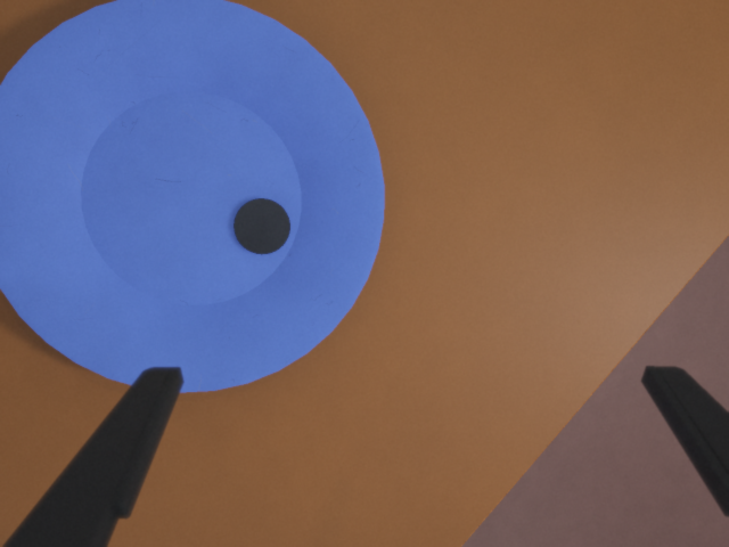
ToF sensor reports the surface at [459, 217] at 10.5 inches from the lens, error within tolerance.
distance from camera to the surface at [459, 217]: 10.5 inches
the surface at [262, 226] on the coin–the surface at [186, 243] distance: 1.3 inches
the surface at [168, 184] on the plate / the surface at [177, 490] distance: 5.4 inches
